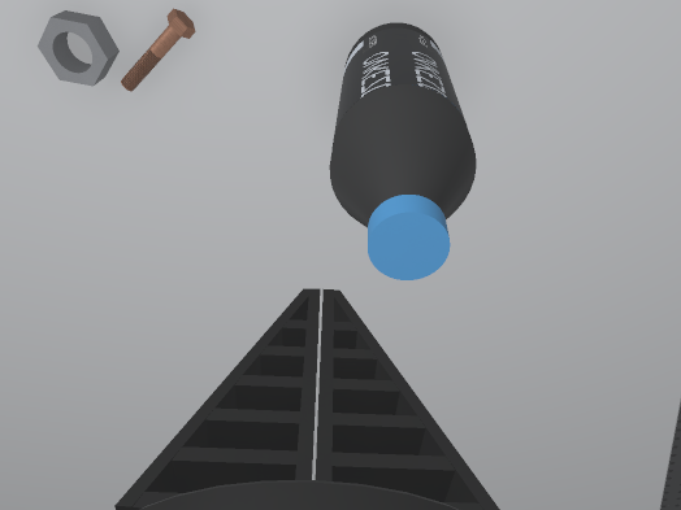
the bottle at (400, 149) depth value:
0.22 m
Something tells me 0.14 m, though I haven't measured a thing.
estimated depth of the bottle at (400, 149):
0.22 m
